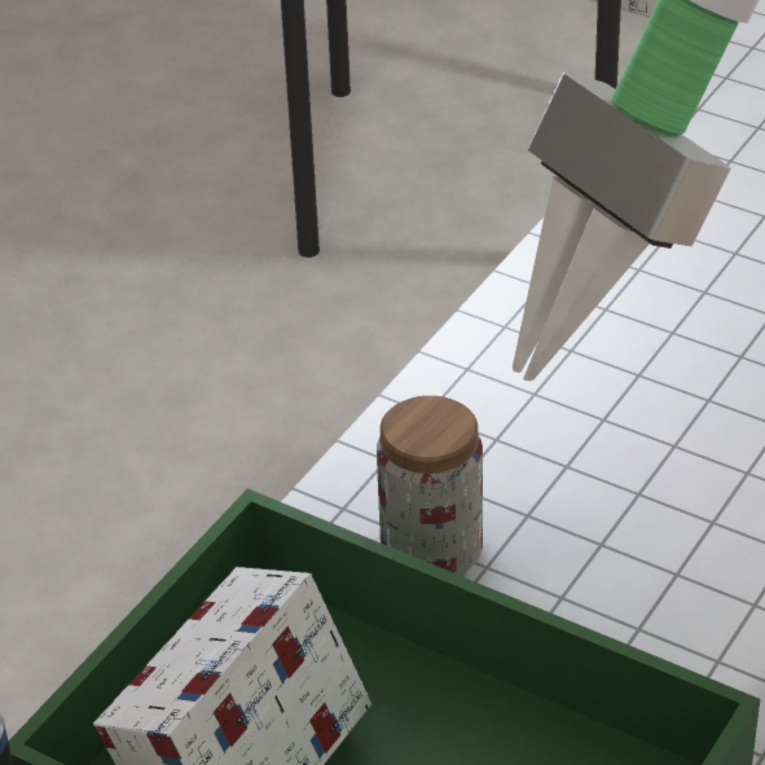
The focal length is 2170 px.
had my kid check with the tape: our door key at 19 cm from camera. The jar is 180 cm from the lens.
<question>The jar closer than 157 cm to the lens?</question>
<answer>no</answer>
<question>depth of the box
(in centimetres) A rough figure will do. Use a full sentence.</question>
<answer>The box is at a depth of 161 cm.</answer>
